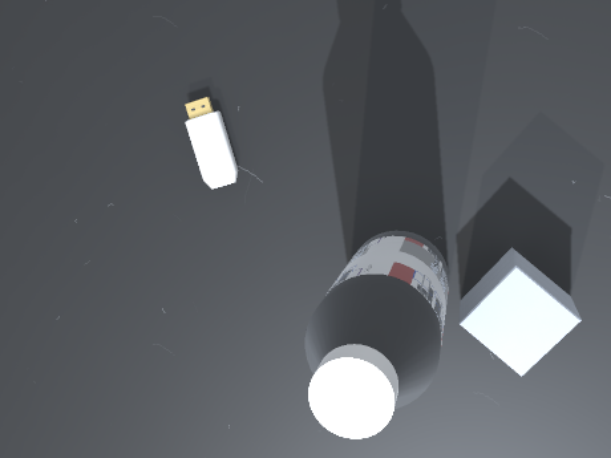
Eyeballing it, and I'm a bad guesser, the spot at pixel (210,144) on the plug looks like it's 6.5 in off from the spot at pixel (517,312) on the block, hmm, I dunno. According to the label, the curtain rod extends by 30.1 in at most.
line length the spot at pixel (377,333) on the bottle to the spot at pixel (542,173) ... 6.1 in
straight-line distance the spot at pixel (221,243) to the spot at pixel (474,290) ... 5.8 in
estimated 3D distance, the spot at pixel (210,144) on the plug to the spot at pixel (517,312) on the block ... 7.3 in
